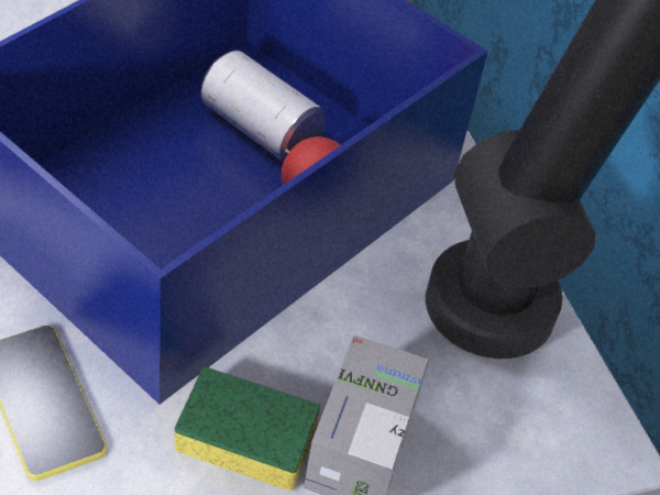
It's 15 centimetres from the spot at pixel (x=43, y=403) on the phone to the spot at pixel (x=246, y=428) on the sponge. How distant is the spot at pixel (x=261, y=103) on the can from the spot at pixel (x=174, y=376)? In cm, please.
around 26.9 cm
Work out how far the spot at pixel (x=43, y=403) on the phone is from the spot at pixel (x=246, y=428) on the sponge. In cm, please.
15 cm
